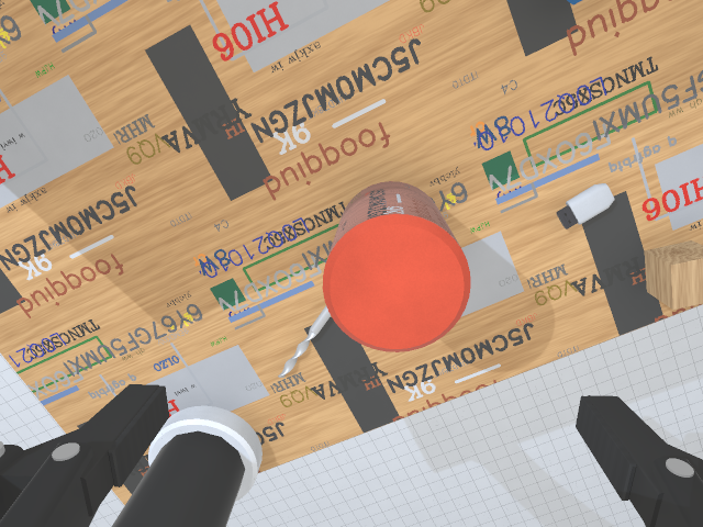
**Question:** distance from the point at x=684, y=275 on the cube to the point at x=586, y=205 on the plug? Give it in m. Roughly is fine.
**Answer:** 0.08 m.

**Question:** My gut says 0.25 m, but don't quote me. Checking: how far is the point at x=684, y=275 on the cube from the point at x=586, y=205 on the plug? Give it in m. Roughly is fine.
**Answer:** 0.08 m.

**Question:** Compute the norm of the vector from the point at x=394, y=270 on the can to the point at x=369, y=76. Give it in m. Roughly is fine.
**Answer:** 0.15 m.

